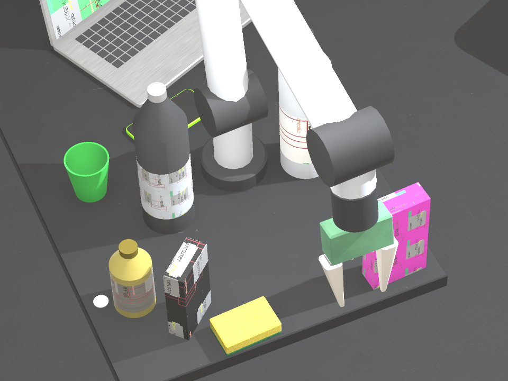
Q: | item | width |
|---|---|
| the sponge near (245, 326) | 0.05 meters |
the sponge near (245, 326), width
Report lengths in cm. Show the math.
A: True size = 5.0 cm, as given
There's nothing to calculate: the width is 5.0 cm.
